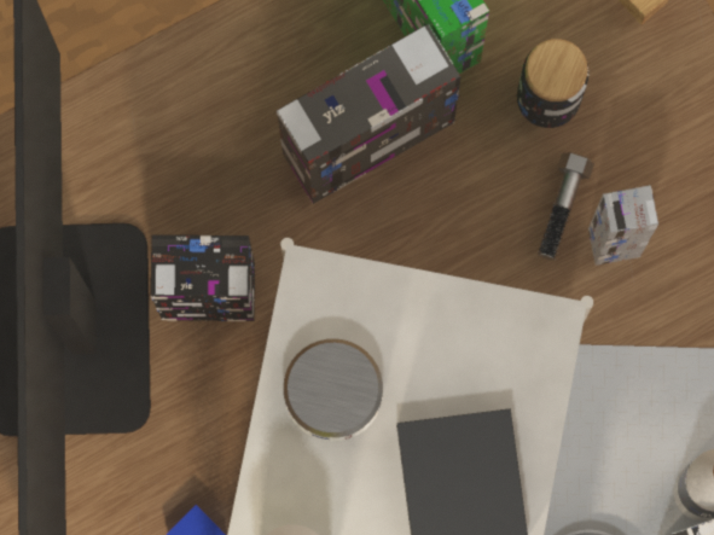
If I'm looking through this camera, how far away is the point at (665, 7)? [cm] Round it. 305
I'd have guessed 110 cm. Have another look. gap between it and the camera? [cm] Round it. 305
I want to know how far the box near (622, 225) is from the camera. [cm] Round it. 281
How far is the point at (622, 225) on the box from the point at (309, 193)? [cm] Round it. 35
